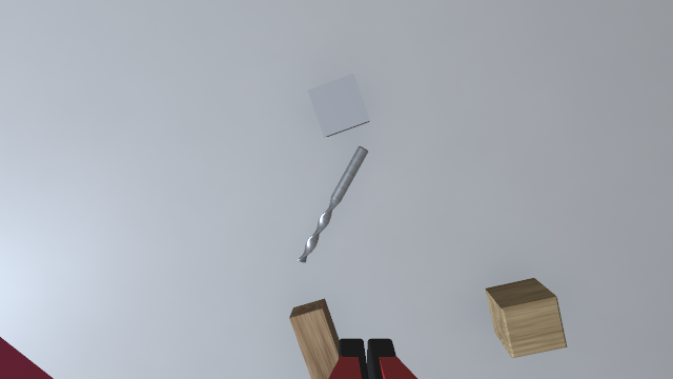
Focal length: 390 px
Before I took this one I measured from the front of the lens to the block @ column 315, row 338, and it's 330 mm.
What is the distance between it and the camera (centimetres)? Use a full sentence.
In camera coordinates, the block @ column 315, row 338 has a depth of 33 centimeters.
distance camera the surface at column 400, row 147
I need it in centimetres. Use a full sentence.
The distance from the camera to the surface at column 400, row 147 is 32.5 centimeters.
